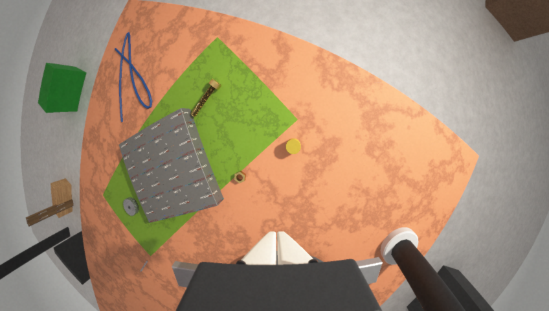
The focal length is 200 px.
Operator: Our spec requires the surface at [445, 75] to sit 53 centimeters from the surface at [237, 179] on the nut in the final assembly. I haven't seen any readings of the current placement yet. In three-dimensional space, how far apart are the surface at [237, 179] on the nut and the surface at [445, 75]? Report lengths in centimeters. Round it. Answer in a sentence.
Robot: Measured in 3D, the distance from the surface at [237, 179] on the nut to the surface at [445, 75] is 155 centimeters.
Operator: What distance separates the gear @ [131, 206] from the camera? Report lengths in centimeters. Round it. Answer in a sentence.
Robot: Measured from the camera, the gear @ [131, 206] is 41 centimeters away.
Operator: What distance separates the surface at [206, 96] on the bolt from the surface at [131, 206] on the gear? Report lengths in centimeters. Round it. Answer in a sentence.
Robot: Measured point to point, the surface at [206, 96] on the bolt and the surface at [131, 206] on the gear are 33 centimeters apart.
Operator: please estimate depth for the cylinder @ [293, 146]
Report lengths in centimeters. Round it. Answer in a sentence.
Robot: Relative to the camera, the cylinder @ [293, 146] sits at a depth of 34 centimeters.
